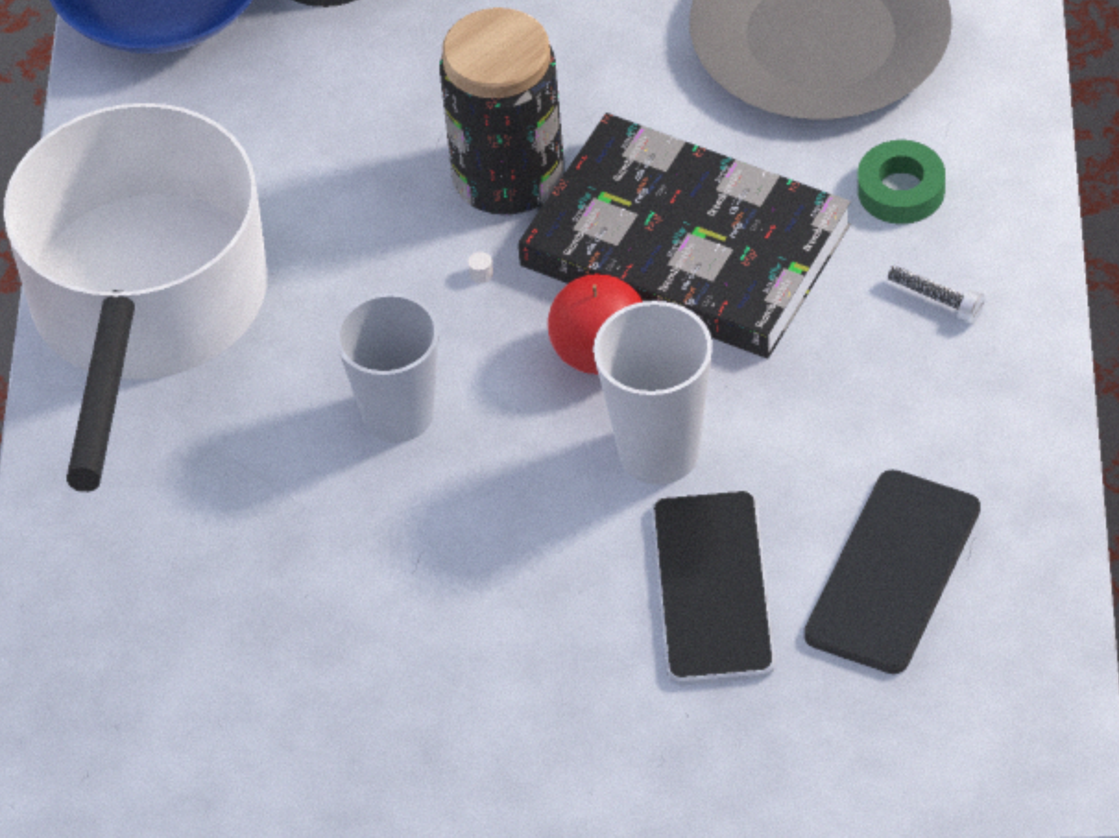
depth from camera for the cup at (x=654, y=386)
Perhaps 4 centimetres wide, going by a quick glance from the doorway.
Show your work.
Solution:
Actual span ≈ 6.7 cm
Edges: (603, 386), (704, 398)
Apparent span = √((704 − 603)² + (398 − 386)²) = 102 px
Focal length ≈ 4160 px
Depth = focal length × actual span / apparent span = 4160 × 6.7 / 102 = 273.3 cm
